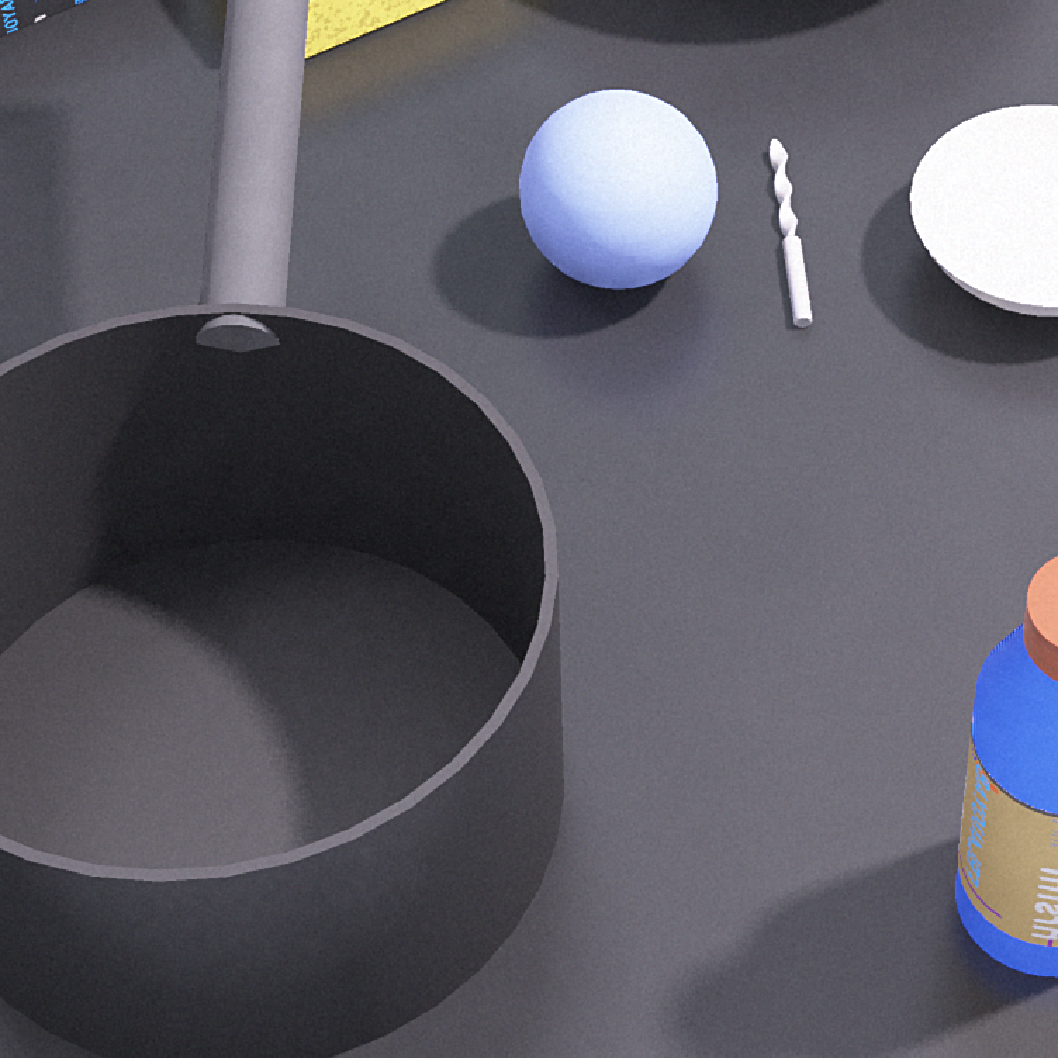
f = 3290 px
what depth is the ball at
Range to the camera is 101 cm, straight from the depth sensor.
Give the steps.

Depth ≈ 101.0 cm (from the question)
Answer: 101.0 cm
